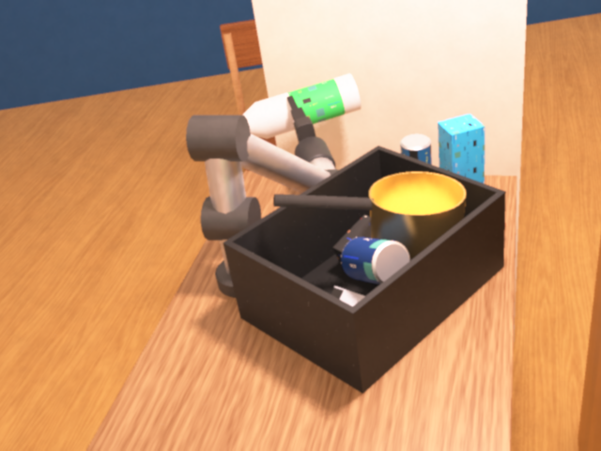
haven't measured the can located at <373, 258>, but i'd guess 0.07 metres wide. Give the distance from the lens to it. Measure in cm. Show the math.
Physical size ≈ 7.0 cm
Edge pixels: (372, 282), (378, 239)
Size in pixels = √((378 − 372)² + (282 − 239)²) = 43 px
Focal length ≈ 770 px
Depth = focal length × physical size ÷ size in pixels = 770 × 7.0 ÷ 43 = 125.3 cm
